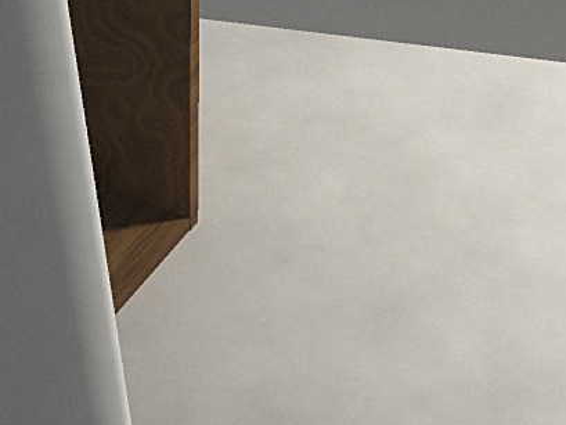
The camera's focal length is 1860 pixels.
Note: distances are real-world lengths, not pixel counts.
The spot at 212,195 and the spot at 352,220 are 8.2 centimetres apart.
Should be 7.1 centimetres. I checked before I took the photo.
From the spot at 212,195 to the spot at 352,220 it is 7.1 centimetres.
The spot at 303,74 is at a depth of 101 centimetres.
